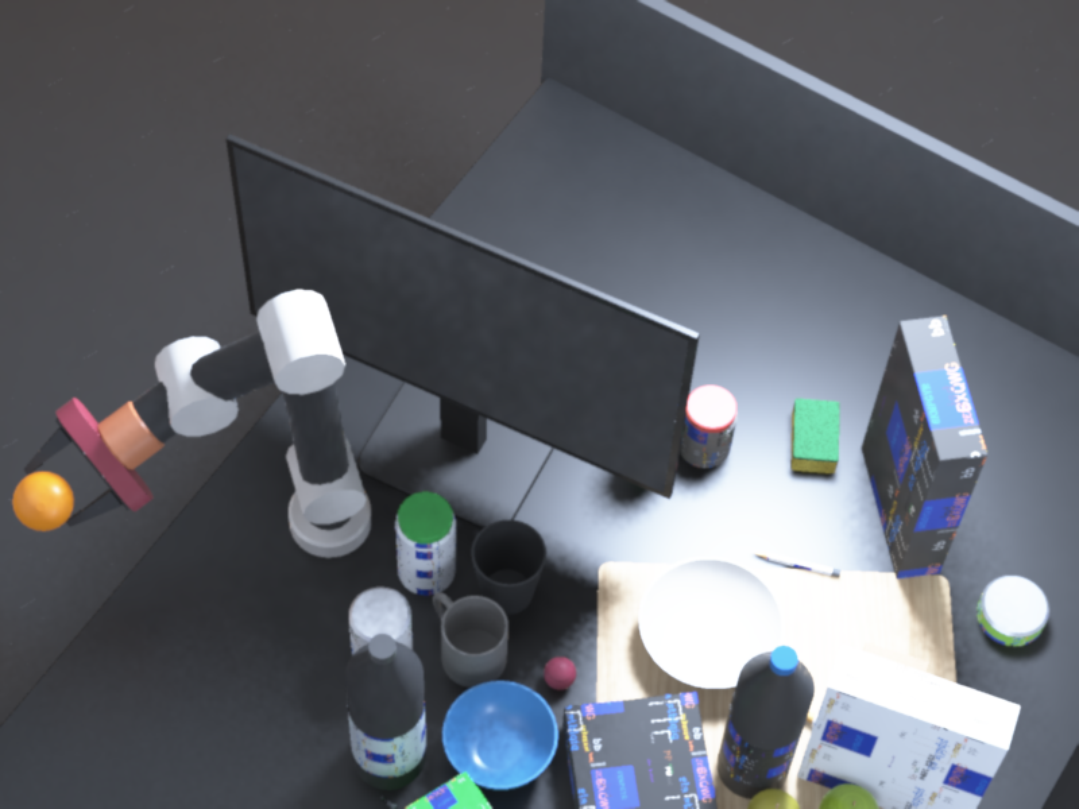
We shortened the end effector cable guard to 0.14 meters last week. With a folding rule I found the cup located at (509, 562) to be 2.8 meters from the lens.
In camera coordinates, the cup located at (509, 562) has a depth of 2.8 meters.
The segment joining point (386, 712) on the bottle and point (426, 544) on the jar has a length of 0.3 meters.
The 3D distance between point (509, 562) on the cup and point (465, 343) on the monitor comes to 0.3 meters.
